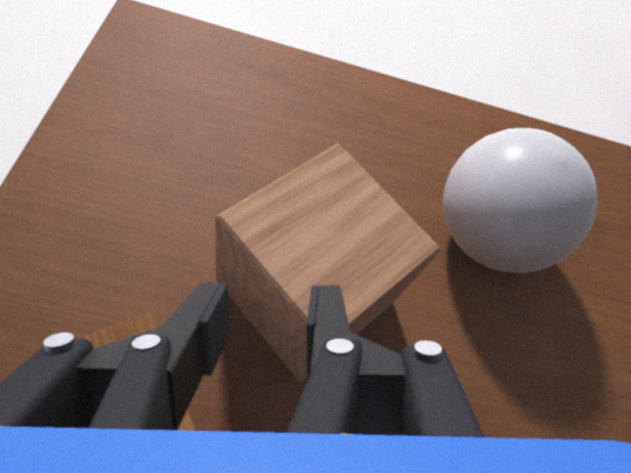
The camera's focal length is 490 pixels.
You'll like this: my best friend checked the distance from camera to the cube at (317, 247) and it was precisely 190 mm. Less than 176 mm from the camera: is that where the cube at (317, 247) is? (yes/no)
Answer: No.
